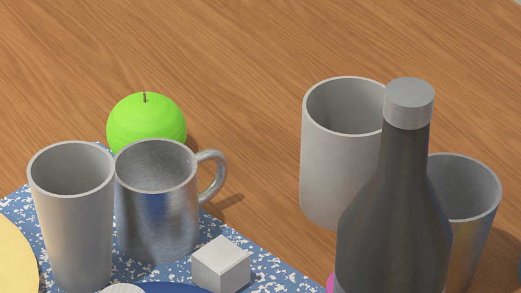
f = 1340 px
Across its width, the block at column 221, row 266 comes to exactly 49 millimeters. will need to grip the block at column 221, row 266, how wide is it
49 millimeters
